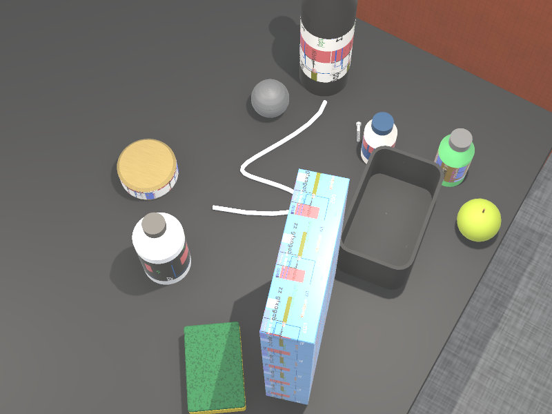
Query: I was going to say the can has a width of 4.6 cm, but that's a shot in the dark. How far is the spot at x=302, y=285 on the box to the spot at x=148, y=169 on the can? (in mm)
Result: 434
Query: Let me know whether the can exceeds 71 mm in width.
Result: Yes.
